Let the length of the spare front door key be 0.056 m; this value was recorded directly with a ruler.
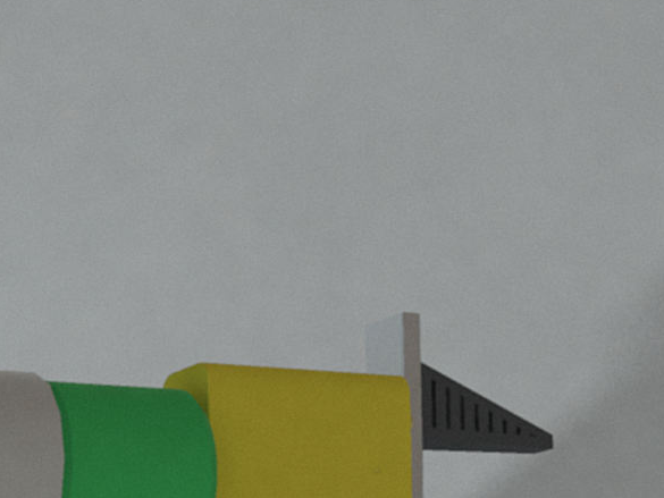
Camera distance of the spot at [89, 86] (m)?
Approximately 1.154 m.
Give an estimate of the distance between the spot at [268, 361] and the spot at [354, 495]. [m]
Roughly 0.332 m in a straight line.
